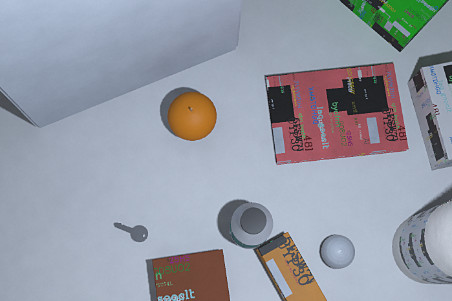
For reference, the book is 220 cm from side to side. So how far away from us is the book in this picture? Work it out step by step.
220 cm can't be right, so I'll go by the picture.
Actual size ≈ 11.9 cm
Edges: (332, 70), (341, 157)
Size in pixels = √((341 - 332)² + (157 - 70)²) = 87 px
Focal length ≈ 770 px
Distance from the camera = focal length · actual size / size in pixels = 770 · 11.9 / 87 = 105.3 cm
